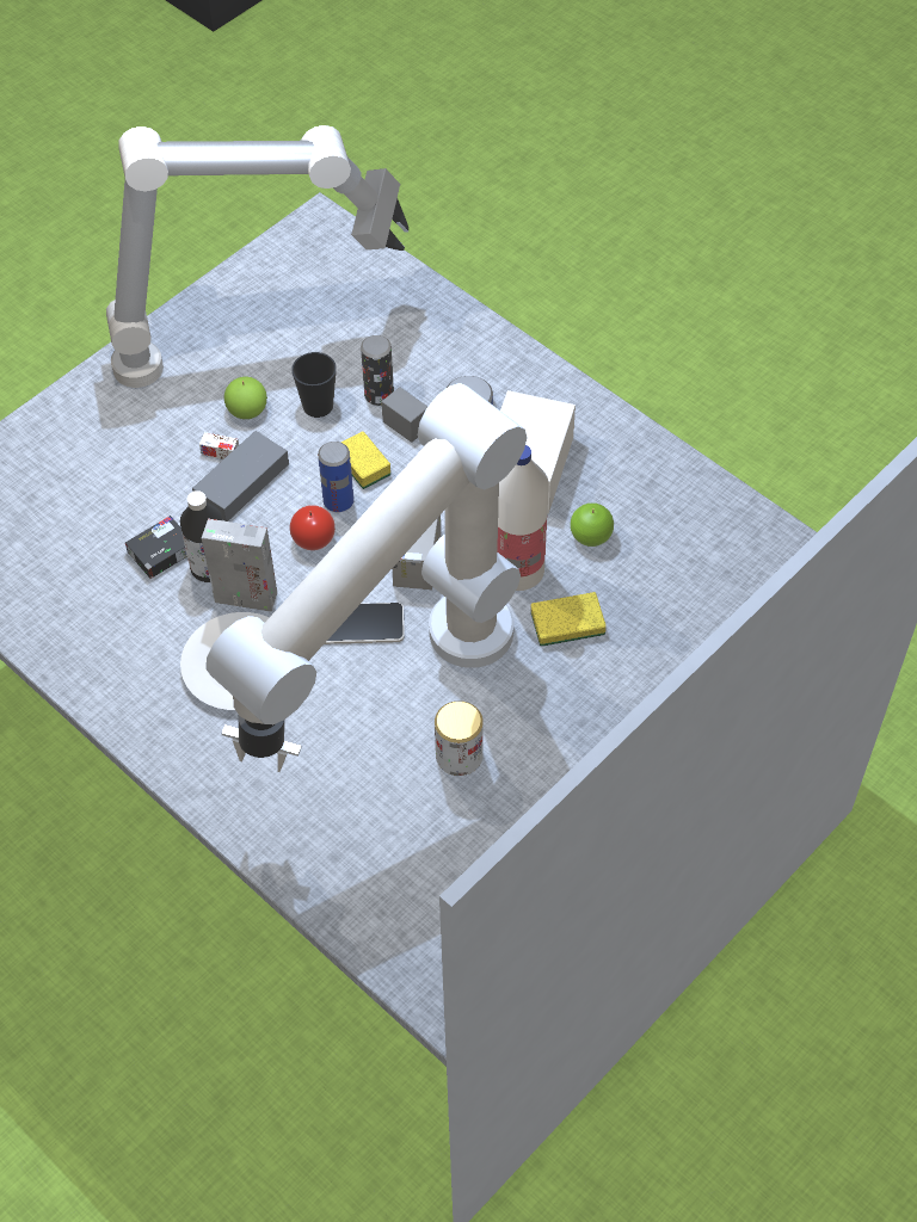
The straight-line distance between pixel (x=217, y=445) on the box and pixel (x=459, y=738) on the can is 2.5 feet.
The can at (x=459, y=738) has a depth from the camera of 9.2 feet.
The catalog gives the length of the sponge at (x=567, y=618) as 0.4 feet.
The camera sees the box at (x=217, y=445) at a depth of 11.6 feet.
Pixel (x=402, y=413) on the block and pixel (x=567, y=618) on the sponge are 1.8 feet apart.
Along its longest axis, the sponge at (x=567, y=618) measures 0.4 feet.
